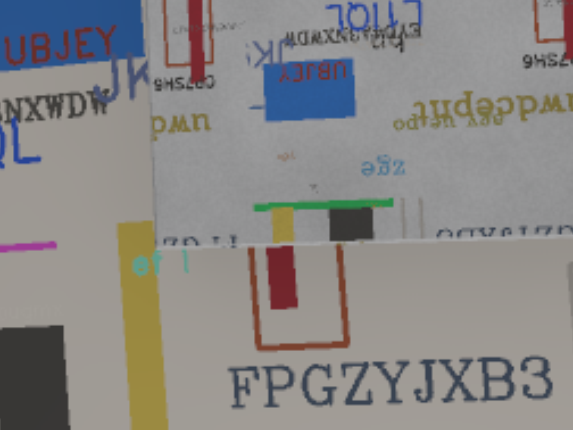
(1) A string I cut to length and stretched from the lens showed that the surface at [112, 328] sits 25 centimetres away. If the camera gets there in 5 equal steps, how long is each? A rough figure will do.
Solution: 5 centimetres
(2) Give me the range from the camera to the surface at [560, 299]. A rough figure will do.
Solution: 23 centimetres
